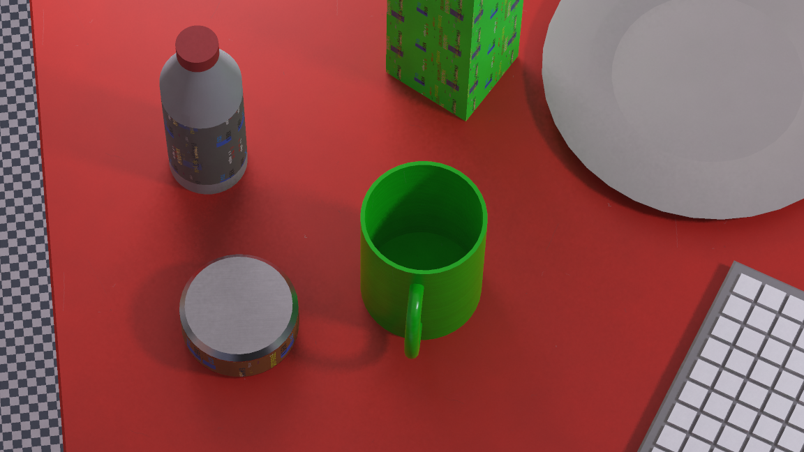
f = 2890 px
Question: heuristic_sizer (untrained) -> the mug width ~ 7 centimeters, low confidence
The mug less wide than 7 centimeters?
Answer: No.

